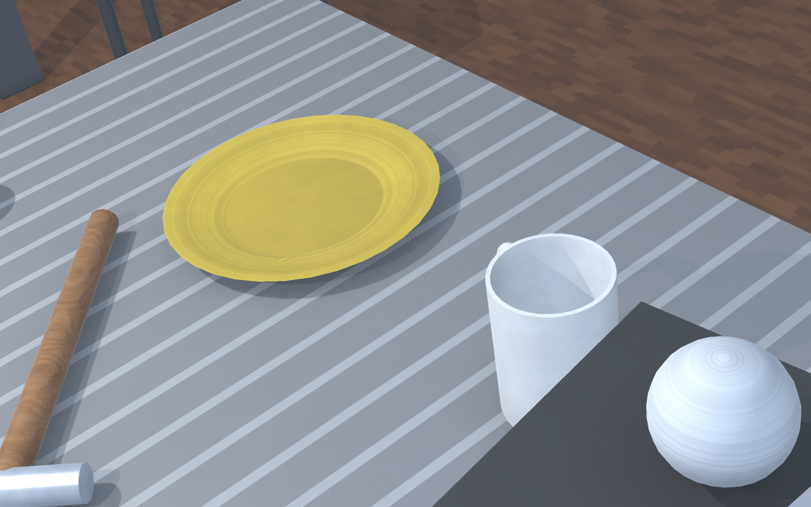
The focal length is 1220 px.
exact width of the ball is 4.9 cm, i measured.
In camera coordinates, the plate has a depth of 91.9 cm.
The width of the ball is 4.9 cm.
